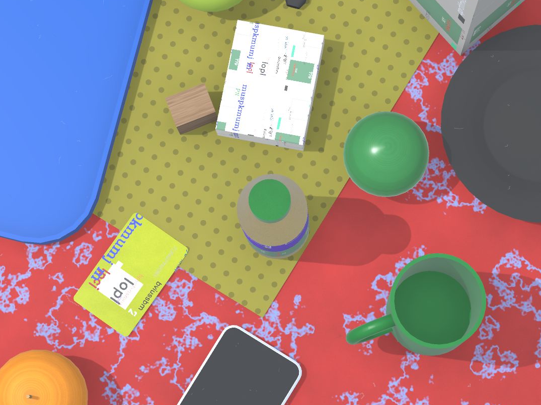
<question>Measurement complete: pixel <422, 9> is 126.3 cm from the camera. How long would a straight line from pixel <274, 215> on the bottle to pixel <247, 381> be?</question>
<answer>approximately 17.6 cm</answer>
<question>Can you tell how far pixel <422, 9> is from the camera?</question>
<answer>126.3 cm</answer>
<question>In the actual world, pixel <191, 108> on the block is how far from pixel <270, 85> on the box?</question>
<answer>approximately 6.5 cm</answer>
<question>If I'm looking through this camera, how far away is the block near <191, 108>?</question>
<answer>approximately 124 cm</answer>
